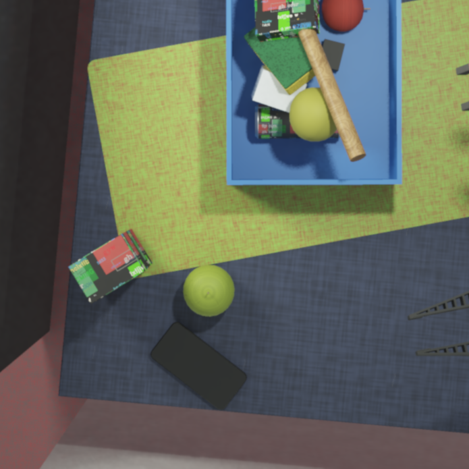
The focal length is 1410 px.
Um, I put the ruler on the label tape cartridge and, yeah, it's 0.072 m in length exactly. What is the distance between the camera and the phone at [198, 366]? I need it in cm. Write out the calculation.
Real size ~ 14.5 cm
Edge pixels: (162, 337), (235, 394)
Size in pixels = sqrt((235 - 162)**2 + (394 - 337)**2) = 93 px
Distance from the camera = focal length * real size / size in pixels = 1410 * 14.5 / 93 = 219.8 cm
